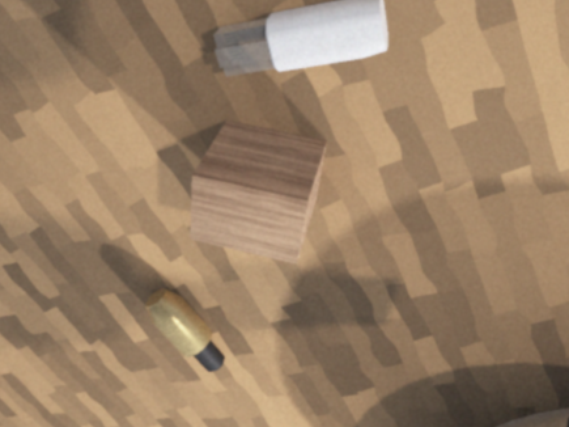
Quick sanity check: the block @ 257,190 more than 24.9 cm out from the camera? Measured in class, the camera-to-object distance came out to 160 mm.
No.

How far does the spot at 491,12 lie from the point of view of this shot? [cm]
15.6 cm.

